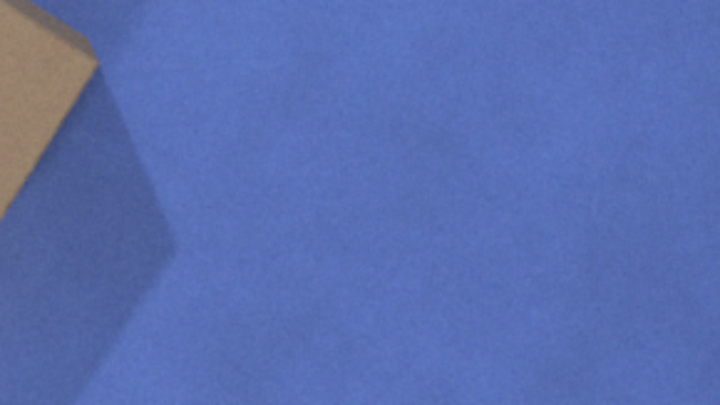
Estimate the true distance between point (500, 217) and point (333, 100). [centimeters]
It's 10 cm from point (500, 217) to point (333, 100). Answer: 10 centimetres.
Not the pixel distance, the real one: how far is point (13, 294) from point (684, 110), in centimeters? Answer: 31.7 centimetres.
